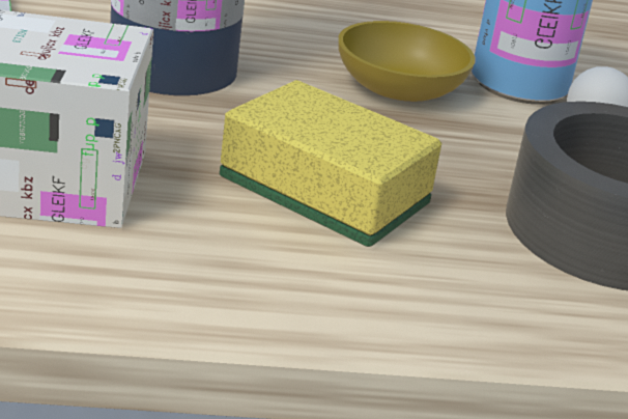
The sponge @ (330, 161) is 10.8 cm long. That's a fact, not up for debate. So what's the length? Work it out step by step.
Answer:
Physical span = 10.8 cm (your figure)
So the length is 10.8 cm.
